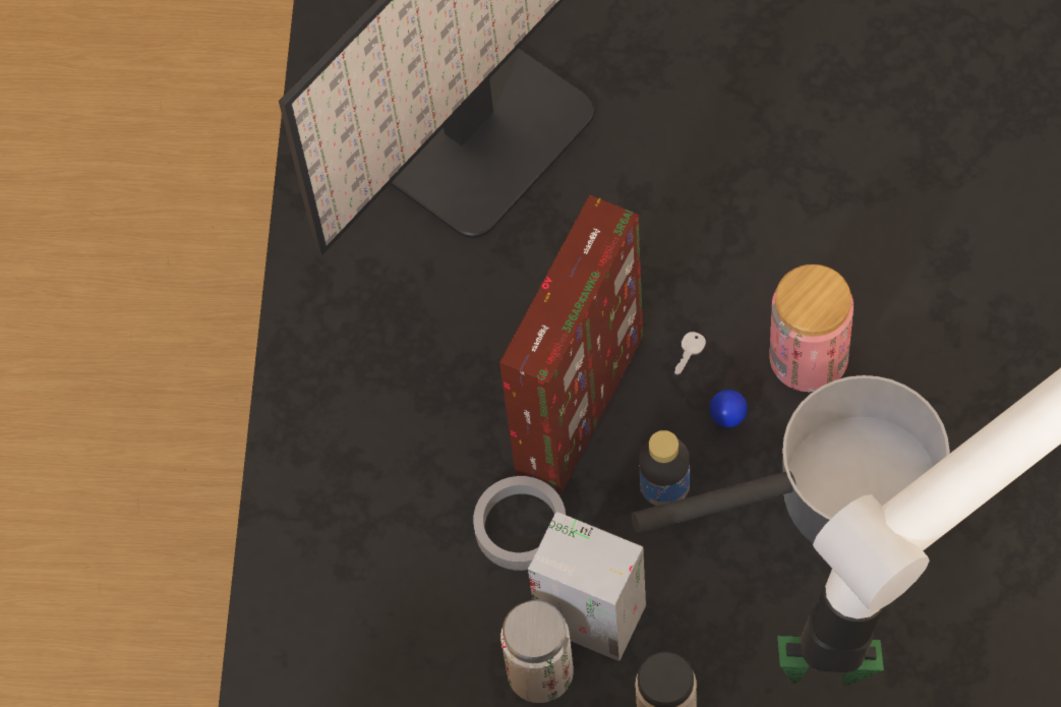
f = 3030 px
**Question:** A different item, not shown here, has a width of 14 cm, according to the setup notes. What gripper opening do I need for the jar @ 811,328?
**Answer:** 8 cm

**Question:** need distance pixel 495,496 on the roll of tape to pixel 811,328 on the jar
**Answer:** 38 cm

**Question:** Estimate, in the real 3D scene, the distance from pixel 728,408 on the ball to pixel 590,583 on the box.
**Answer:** 31 cm

